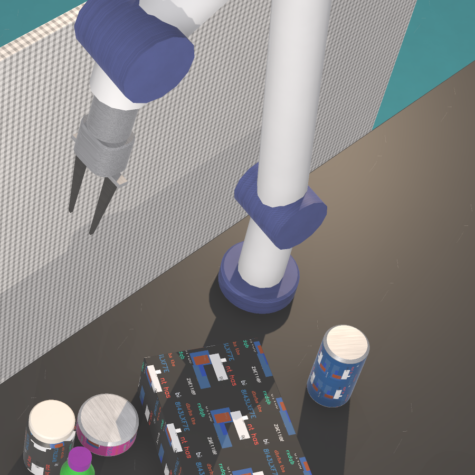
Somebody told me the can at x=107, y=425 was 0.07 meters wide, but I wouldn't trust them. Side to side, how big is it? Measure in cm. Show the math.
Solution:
Depth ~ 199.6 cm
Edge pixels: (77, 418), (137, 430)
Apparent span = sqrt((137 - 77)**2 + (430 - 418)**2) = 61 px
Focal length ~ 1450 px
Physical span = depth * apparent span / focal length = 199.6 * 61 / 1450 = 8.4 cm
